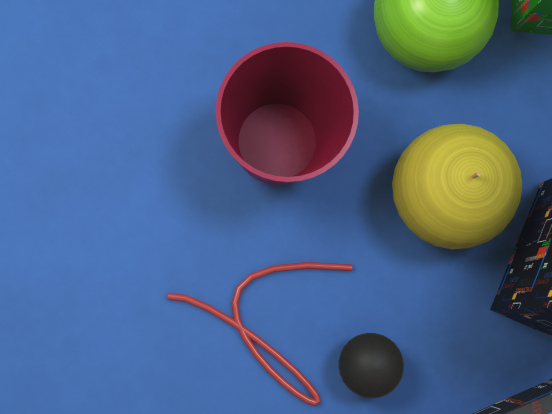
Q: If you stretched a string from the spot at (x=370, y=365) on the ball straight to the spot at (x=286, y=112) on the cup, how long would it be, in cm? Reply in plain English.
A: Just about 18.6 cm.
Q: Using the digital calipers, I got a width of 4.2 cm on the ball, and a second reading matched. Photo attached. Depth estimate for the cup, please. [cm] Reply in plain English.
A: 59.4 cm.
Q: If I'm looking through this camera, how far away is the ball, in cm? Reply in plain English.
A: 53.4 cm.
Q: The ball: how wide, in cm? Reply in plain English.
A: 4.2 cm, going by the figure you gave.
